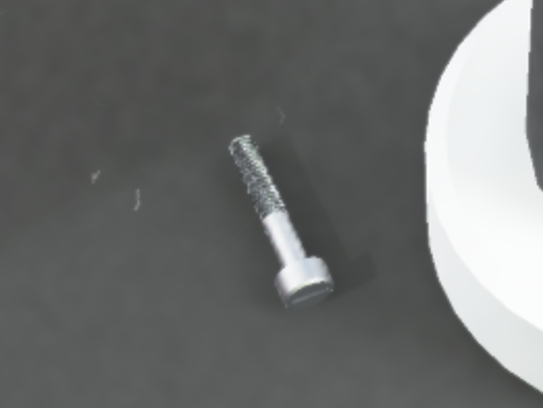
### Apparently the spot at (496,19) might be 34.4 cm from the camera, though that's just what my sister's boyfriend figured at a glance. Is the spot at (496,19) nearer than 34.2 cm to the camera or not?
Nope.

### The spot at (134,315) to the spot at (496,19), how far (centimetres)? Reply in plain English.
Going straight from the spot at (134,315) to the spot at (496,19) covers 9.7 cm.

